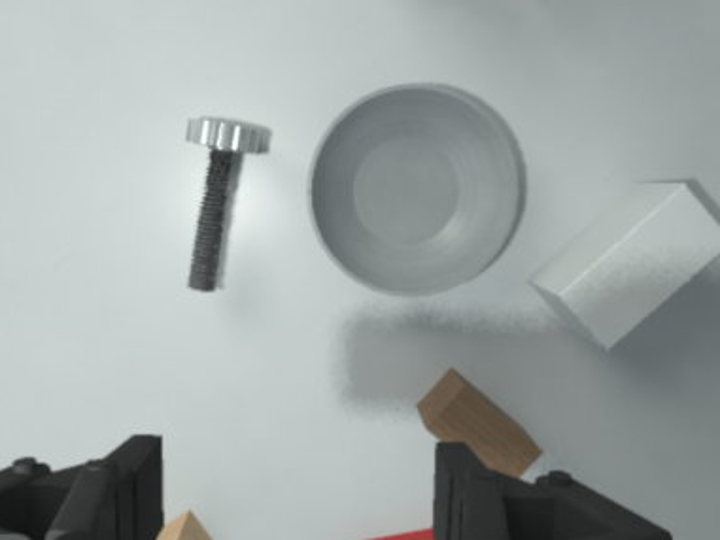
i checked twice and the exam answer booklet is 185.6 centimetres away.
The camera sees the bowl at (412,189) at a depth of 44.5 centimetres.
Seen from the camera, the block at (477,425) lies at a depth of 42.9 centimetres.
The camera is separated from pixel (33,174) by 43.2 centimetres.
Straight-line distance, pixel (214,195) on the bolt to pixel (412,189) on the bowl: 13.4 centimetres.
